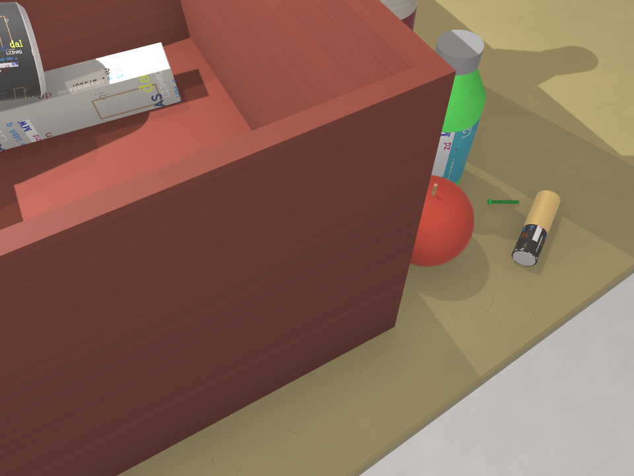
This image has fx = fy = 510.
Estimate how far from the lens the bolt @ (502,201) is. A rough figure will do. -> Depth: 42 centimetres.
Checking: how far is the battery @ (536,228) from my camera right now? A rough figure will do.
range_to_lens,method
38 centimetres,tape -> I'll go with the given 38 centimetres.
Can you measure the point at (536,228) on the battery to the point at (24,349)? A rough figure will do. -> I get 34 centimetres.
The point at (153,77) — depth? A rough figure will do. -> That's 46 centimetres.
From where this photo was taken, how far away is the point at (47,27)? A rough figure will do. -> The depth is 47 centimetres.
